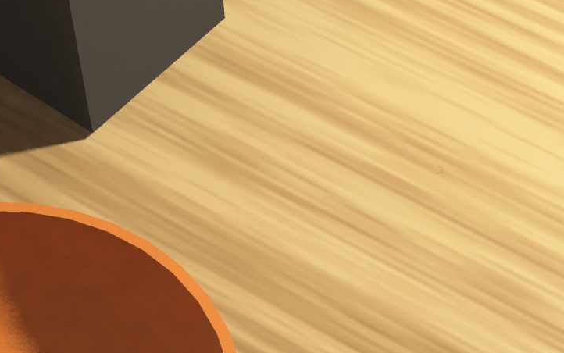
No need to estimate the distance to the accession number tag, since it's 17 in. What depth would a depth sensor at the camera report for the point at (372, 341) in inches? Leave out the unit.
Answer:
18.8
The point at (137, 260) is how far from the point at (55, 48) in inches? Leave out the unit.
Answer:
3
